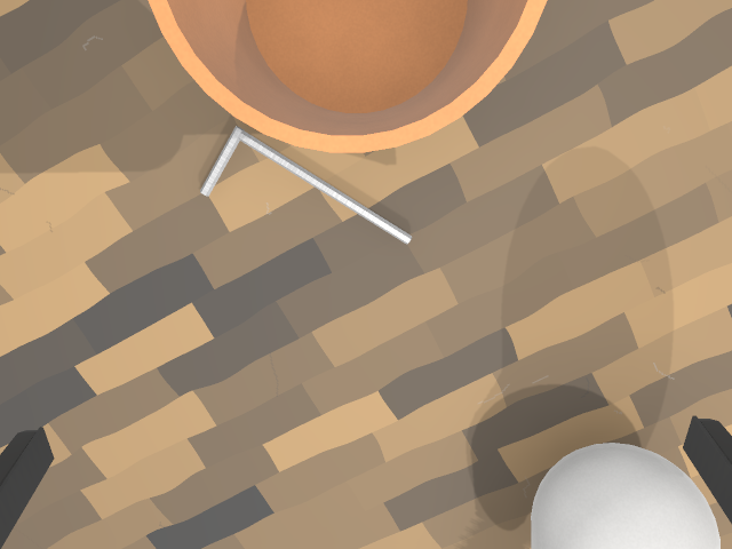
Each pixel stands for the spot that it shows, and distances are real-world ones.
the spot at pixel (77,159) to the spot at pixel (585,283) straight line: 0.168m
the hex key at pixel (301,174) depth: 0.189m
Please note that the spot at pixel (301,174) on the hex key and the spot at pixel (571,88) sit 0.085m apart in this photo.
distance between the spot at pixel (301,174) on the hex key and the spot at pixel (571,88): 0.085m
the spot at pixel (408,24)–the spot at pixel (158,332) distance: 0.128m
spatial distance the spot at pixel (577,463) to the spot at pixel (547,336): 0.041m
